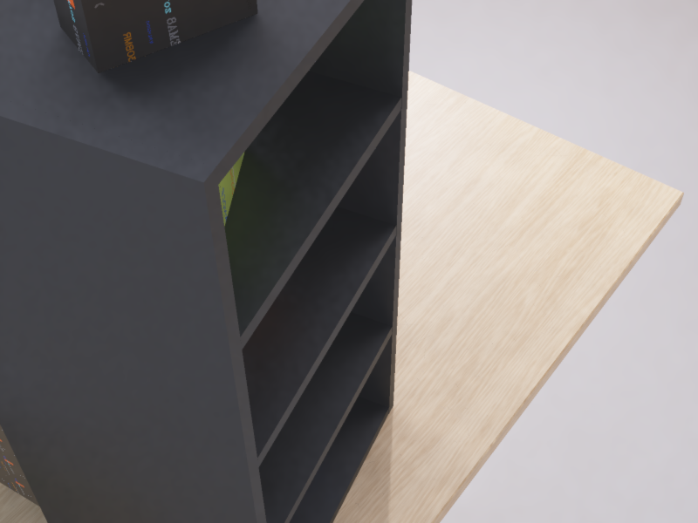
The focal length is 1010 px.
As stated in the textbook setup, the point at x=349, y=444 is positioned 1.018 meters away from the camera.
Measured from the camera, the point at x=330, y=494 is 0.98 meters away.
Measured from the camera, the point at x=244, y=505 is 0.728 meters away.
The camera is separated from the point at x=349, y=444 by 1.018 meters.
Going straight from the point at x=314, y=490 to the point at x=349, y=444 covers 0.062 meters.
